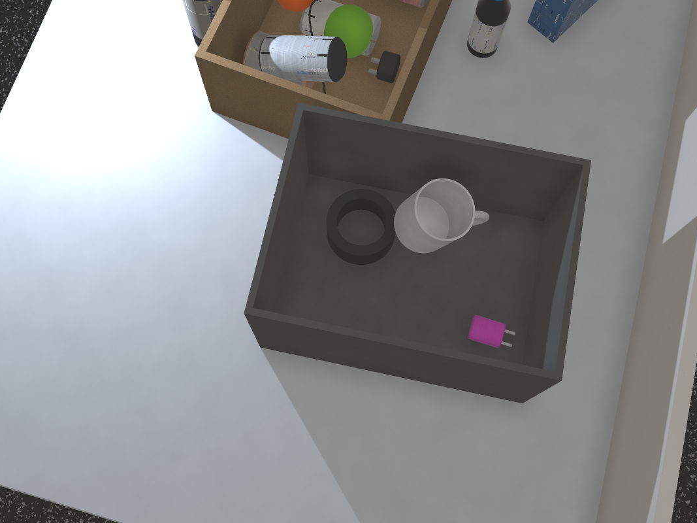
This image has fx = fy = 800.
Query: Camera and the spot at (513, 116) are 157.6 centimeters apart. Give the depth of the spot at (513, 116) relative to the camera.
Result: You said it's 157.6 centimeters.
